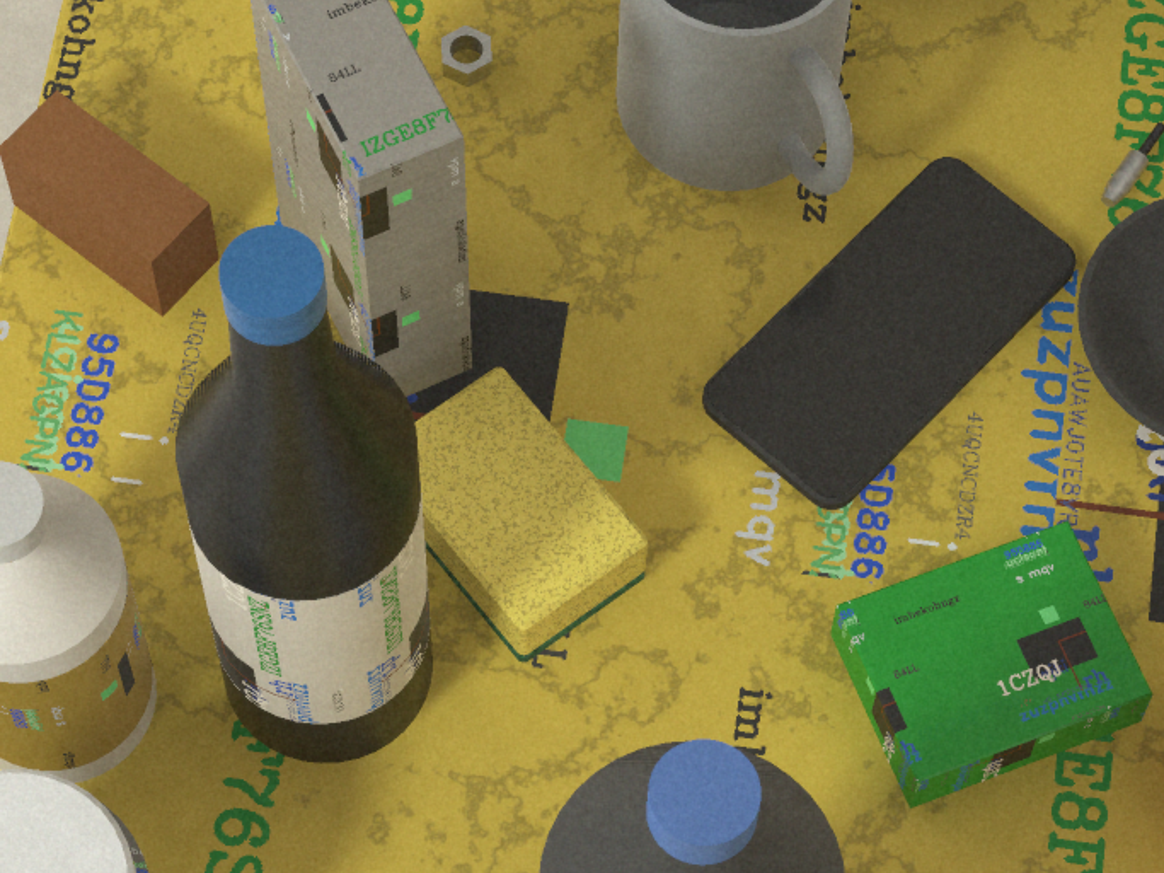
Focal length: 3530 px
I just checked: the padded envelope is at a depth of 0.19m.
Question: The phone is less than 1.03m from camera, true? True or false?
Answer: False

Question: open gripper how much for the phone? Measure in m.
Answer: 0.07m

